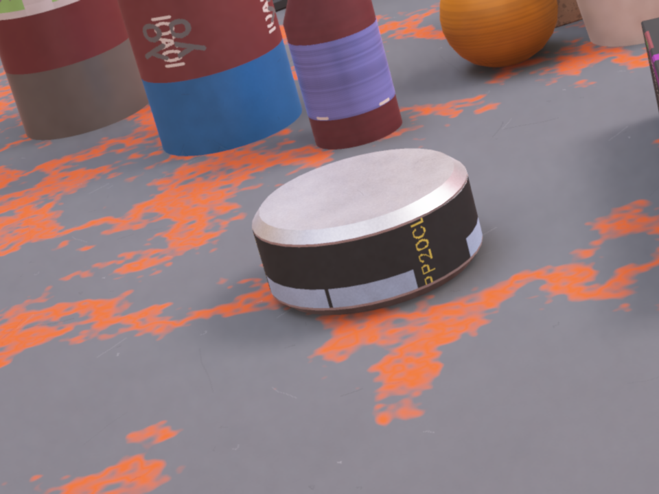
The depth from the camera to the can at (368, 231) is 0.628 m.
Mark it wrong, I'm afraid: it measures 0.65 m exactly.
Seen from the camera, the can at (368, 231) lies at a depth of 0.65 m.
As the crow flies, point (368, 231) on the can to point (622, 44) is 0.3 m.
